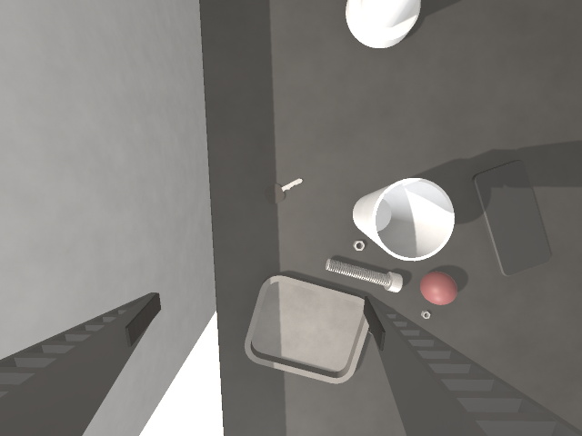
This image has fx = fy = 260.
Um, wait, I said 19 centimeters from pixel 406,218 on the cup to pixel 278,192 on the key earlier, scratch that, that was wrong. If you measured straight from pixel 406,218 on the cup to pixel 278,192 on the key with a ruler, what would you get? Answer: Approximately 16.4 centimeters.
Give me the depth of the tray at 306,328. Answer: It's 36 centimeters away.
